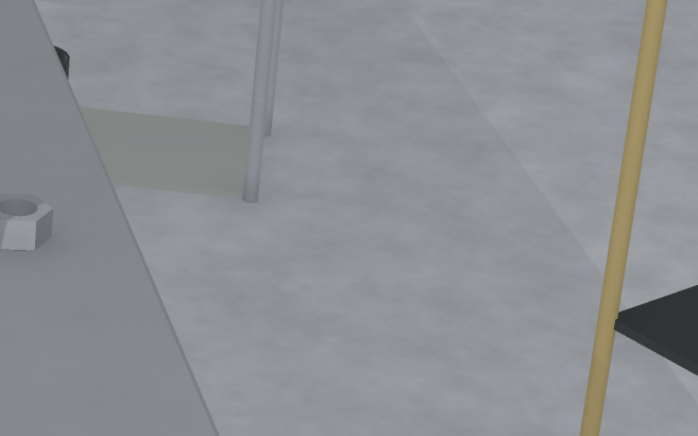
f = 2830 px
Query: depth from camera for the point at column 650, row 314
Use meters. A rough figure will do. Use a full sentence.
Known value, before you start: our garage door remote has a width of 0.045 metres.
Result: The range from the camera to the point at column 650, row 314 is 2 metres.
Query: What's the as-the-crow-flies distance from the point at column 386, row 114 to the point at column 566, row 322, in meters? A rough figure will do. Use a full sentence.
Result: A straight line from the point at column 386, row 114 to the point at column 566, row 322 would be 0.5 metres long.
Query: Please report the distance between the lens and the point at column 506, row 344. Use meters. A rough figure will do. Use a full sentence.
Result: The distance between the lens and the point at column 506, row 344 is 2.5 metres.
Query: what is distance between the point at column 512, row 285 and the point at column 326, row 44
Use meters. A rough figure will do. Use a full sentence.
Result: The distance from the point at column 512, row 285 to the point at column 326, row 44 is 0.6 metres.
